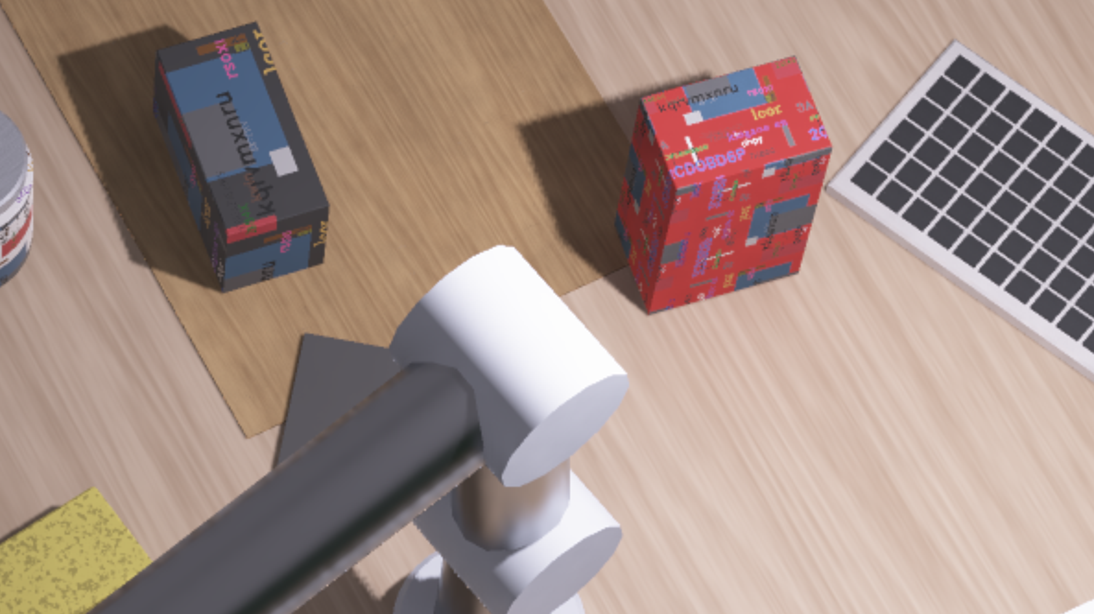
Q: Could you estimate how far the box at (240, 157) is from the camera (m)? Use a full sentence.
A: Relative to the camera, the box at (240, 157) sits at a depth of 3.56 m.
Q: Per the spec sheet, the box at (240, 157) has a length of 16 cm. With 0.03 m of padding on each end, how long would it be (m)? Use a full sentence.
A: That comes to 0.22 m.
